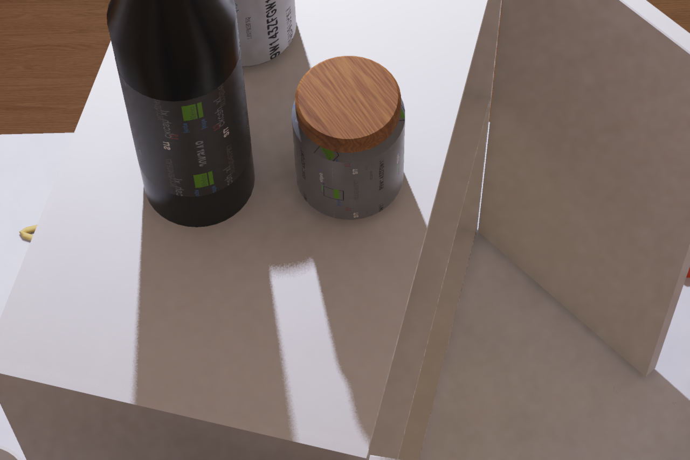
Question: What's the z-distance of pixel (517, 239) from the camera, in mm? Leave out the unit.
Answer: 1616

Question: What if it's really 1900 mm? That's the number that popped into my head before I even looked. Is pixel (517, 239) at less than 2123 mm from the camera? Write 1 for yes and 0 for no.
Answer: 1

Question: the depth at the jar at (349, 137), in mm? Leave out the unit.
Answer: 1051

